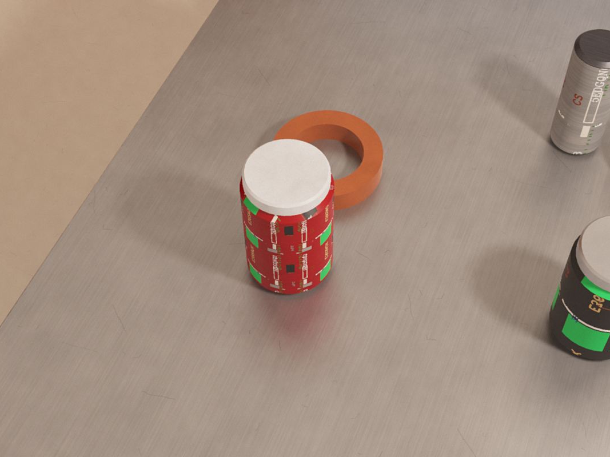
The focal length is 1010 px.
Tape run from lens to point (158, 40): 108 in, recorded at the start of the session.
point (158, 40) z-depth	108 in
